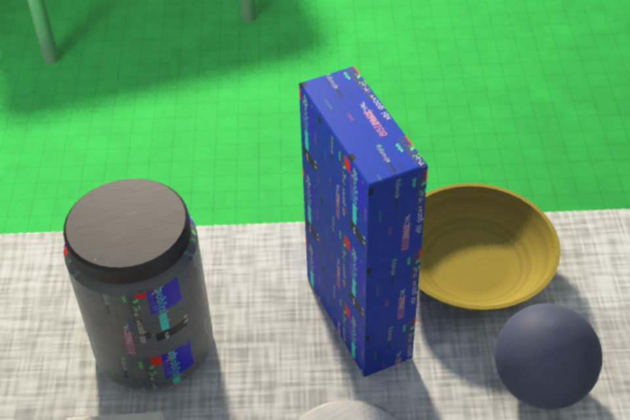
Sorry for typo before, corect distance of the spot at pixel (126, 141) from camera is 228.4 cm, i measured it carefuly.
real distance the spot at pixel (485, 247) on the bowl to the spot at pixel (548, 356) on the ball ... 18.6 cm
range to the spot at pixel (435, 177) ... 219 cm
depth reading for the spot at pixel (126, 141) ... 228.4 cm
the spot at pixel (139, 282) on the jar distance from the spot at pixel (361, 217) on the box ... 17.4 cm
